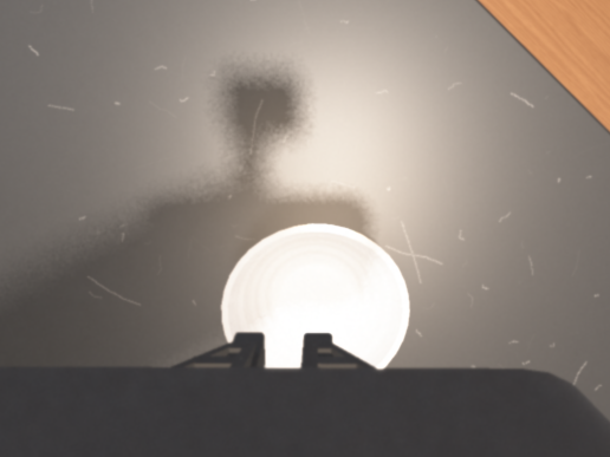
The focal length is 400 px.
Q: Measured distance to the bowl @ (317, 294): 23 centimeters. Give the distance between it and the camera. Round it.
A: 23 centimeters
